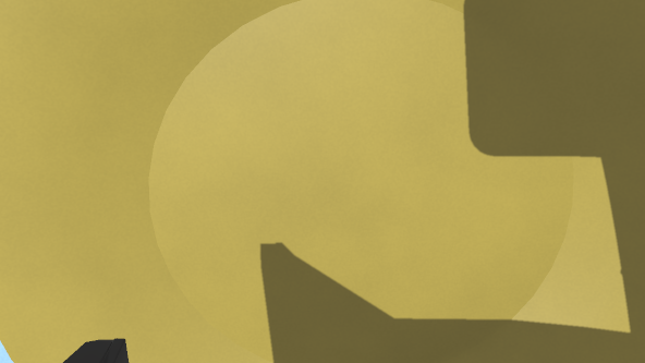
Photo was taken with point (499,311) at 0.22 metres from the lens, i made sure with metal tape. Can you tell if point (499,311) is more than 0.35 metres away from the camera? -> no
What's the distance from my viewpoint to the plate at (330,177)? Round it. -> 0.2 metres.
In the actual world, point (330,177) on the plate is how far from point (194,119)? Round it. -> Straight line: 0.04 metres.
